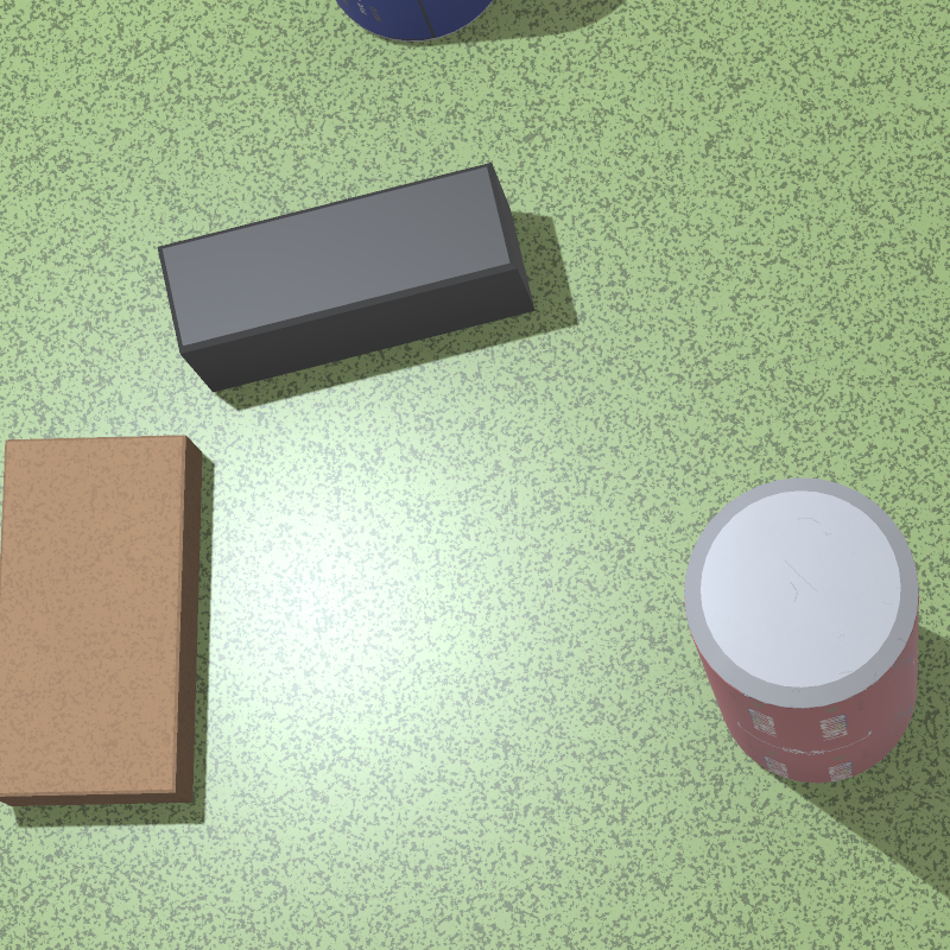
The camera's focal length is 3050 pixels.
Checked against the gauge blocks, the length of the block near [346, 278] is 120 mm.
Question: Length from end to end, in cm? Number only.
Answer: 12

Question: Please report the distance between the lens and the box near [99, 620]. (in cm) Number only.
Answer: 103.9

